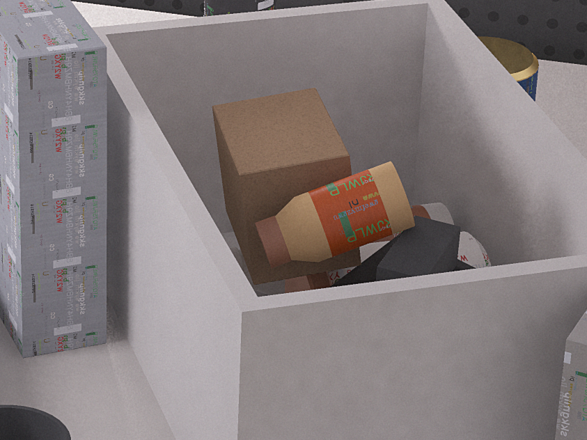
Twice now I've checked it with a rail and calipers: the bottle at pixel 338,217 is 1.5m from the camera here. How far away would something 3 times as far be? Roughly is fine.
It works out to 4.5m.
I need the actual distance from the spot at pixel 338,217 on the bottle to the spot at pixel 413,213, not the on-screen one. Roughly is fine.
It comes to 0.2m.
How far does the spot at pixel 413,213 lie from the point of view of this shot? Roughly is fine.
That's 1.7m.
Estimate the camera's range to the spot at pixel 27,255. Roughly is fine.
1.6m from the camera.
